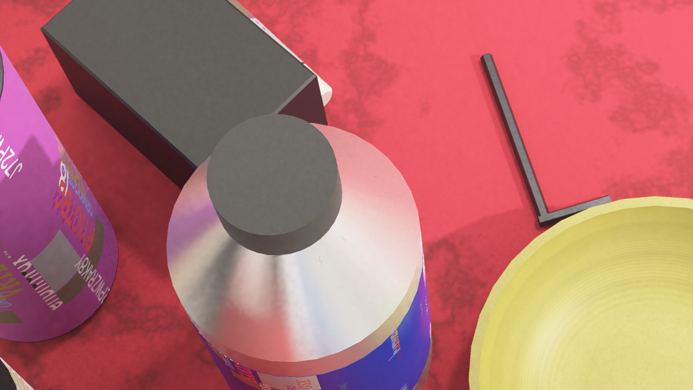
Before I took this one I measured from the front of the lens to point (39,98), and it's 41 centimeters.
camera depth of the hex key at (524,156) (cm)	39
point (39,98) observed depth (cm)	41
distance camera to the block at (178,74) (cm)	37
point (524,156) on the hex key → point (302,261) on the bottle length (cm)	12
